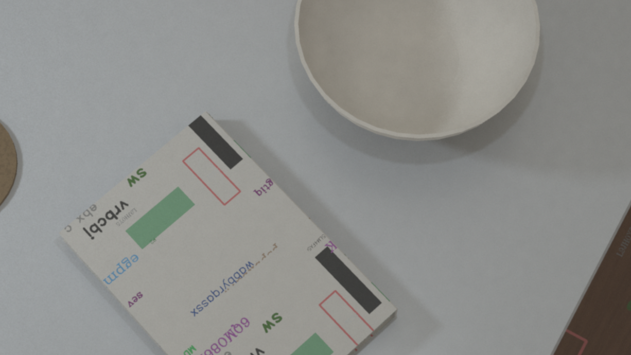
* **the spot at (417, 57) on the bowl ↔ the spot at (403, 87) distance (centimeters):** 2.9
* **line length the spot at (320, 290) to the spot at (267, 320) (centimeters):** 4.4
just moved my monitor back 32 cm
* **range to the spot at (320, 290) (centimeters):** 101.5
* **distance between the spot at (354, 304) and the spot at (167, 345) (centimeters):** 14
